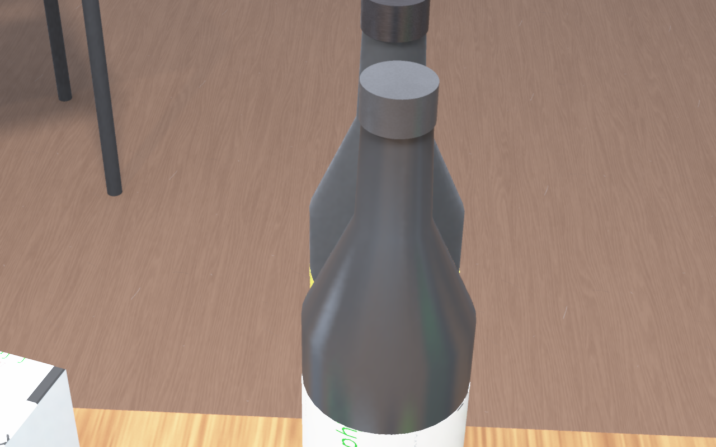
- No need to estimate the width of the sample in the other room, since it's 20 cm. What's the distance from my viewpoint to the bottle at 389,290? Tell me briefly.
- The bottle at 389,290 has a depth from the camera of 46 cm.
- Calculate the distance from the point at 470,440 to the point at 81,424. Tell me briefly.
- The point at 470,440 and the point at 81,424 are 23.5 cm apart.
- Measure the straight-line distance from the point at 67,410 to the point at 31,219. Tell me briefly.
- Measured in 3D, the distance from the point at 67,410 to the point at 31,219 is 156.5 cm.
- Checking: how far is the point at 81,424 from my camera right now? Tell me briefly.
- Seen from the camera, the point at 81,424 lies at a depth of 69.5 cm.
